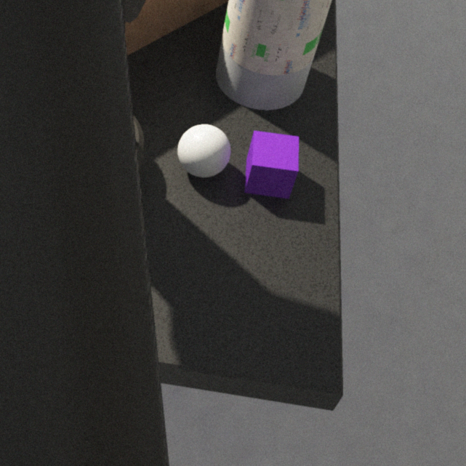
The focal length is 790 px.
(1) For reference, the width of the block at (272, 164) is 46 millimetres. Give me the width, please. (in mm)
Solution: 46
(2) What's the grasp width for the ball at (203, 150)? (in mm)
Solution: 47
